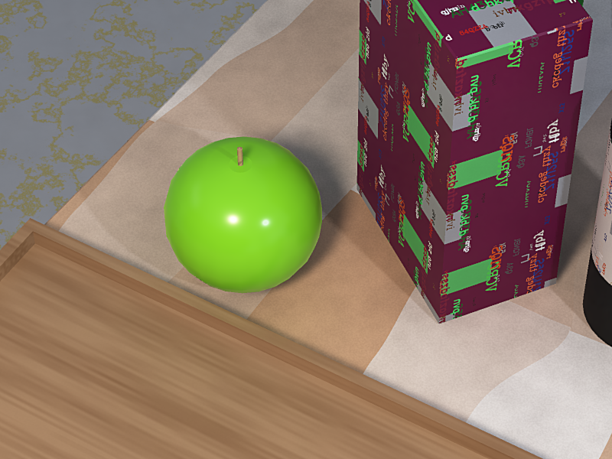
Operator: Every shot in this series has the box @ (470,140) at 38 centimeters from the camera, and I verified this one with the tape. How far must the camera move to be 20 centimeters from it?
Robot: Going by the figure you gave, it's 18 centimeters.
